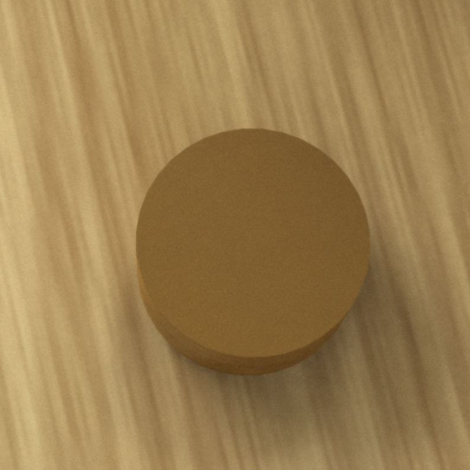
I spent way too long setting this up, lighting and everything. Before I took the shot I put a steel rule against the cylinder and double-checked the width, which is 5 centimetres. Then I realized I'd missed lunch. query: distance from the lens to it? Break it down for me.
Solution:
Actual size ≈ 5.0 cm (your figure)
Endpoints: (136, 251), (370, 251)
Size in the image = 370 - 136 = 234 px
Focal length ≈ 1710 px
Distance from the camera = focal length · actual size / size in the image = 1710 · 5.0 / 234 = 36.5 cm
